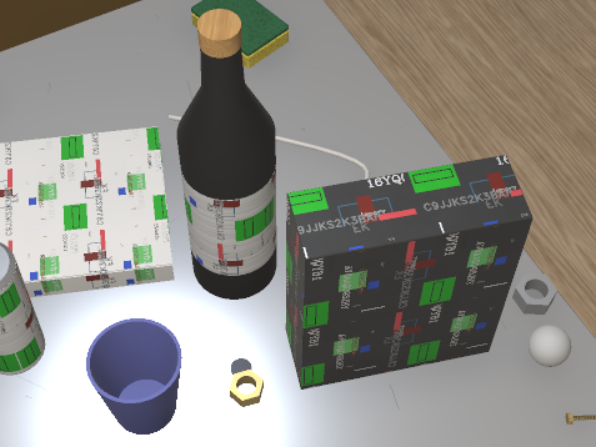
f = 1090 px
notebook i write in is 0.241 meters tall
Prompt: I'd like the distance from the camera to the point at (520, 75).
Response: 2.005 meters.

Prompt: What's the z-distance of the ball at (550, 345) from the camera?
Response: 0.907 meters.

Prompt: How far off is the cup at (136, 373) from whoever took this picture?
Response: 0.91 meters.

